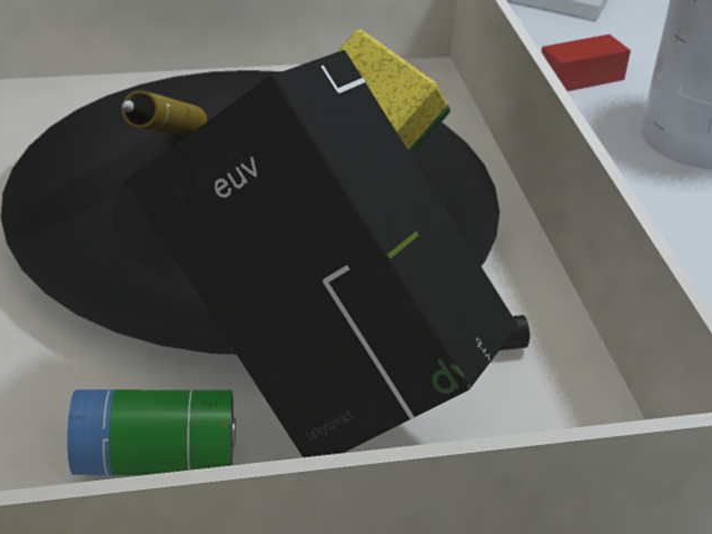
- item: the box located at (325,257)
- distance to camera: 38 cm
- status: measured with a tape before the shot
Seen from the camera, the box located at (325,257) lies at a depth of 38 cm.
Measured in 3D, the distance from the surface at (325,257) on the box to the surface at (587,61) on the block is 32.7 cm.
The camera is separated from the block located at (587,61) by 65.6 cm.
